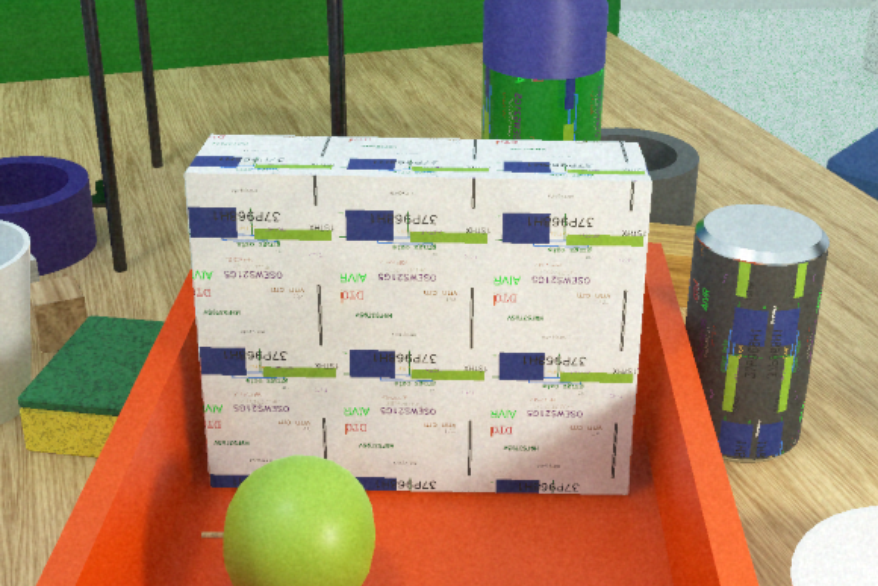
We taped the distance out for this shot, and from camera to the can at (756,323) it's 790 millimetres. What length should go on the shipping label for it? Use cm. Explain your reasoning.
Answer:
Depth ≈ 79.0 cm, as given
Edges: (727, 459), (767, 205)
Apparent size = √((767 - 727)² + (459 - 205)²) = 257 px
Focal length ≈ 1240 px
True size = depth × apparent size / focal length = 79.0 × 257 / 1240 = 16.4 cm
